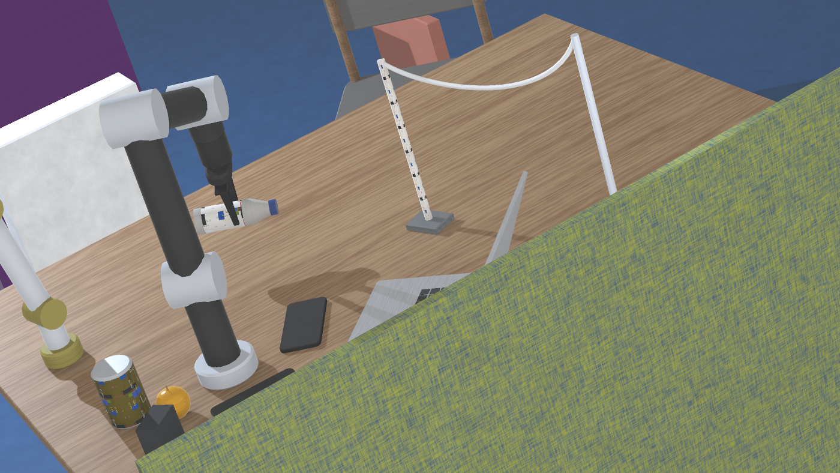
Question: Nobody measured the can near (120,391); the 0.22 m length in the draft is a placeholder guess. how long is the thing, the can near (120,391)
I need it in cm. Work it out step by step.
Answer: Depth ~ 321.3 cm
Edge pixels: (107, 358), (135, 425)
Size in the image = sqrt((135 - 107)**2 + (425 - 358)**2) = 73 px
Focal length ~ 1880 px
Physical size = depth * size in the image / focal length = 321.3 * 73 / 1880 = 12.5 cm
